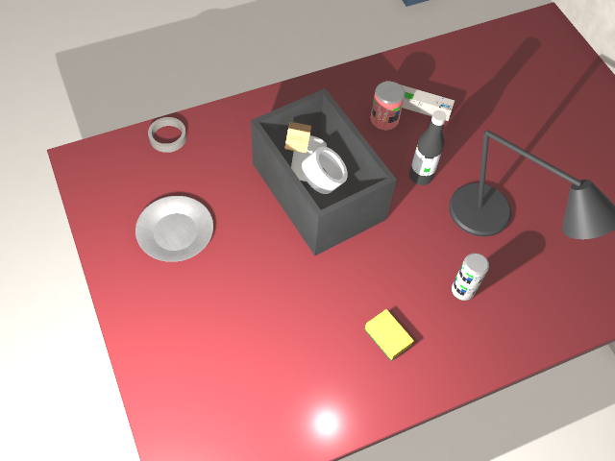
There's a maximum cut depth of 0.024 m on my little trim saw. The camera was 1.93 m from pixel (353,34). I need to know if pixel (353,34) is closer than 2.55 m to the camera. Yes.
